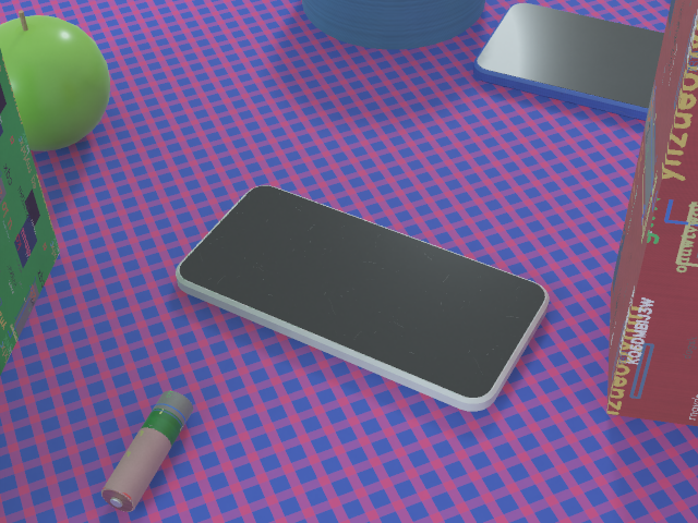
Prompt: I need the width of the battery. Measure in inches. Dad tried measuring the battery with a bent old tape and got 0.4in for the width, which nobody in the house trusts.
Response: 0.5in

